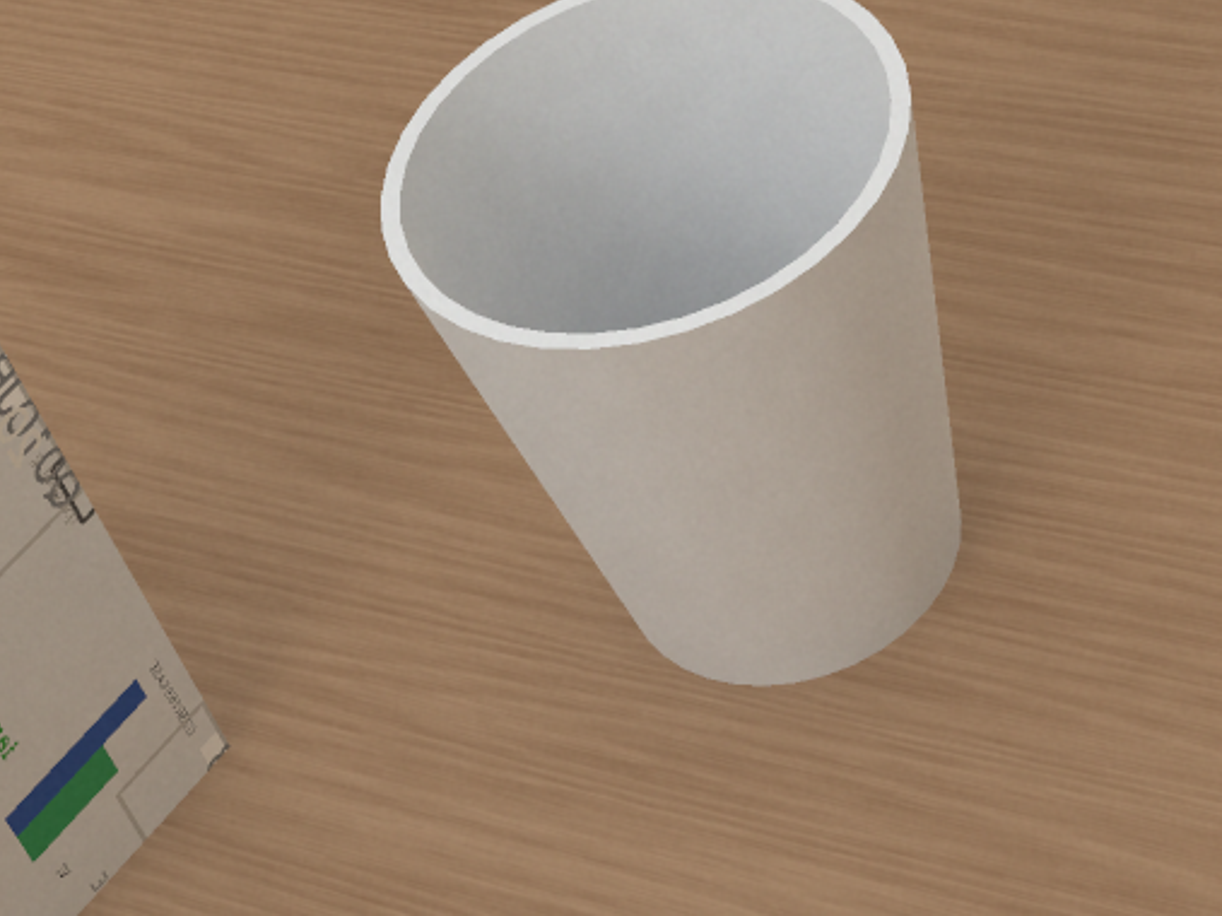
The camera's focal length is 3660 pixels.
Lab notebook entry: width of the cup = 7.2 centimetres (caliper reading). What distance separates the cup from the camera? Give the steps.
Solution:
Actual size = 7.2 cm (given)
Edge pixels: (524, 454), (918, 185)
Size in the image = √((918 − 524)² + (454 − 185)²) = 477 px
Depth = focal length × actual size / size in the image = 3660 × 7.2 / 477 = 55.2 cm
